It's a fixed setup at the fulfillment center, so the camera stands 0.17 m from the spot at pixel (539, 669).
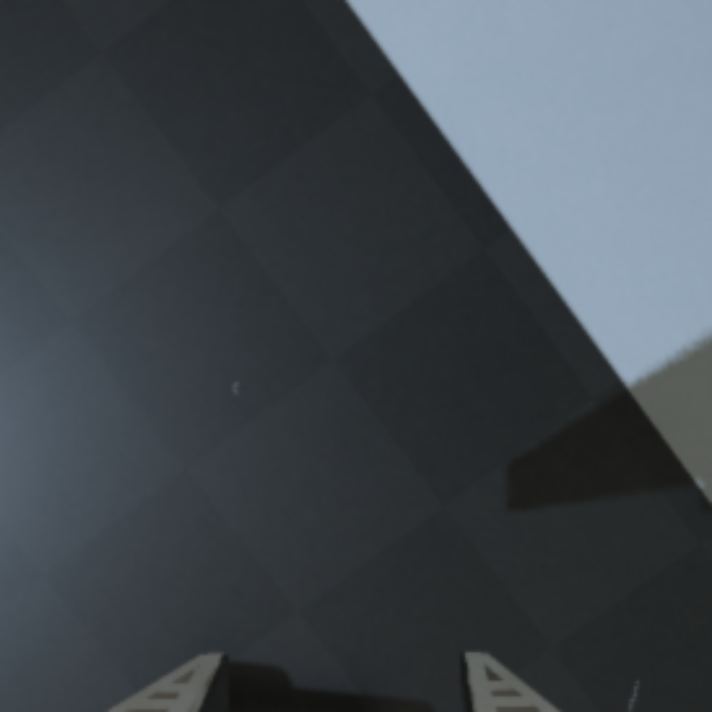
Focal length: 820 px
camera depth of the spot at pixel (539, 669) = 0.17 m
